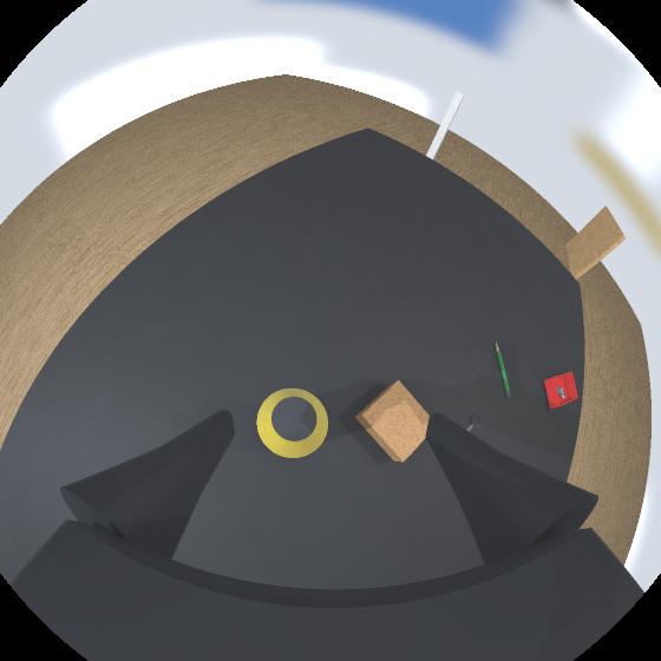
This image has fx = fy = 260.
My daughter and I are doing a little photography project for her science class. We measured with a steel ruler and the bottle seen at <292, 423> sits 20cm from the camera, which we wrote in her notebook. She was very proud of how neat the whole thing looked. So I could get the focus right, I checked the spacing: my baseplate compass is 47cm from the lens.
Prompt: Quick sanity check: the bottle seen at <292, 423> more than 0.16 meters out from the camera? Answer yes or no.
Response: yes

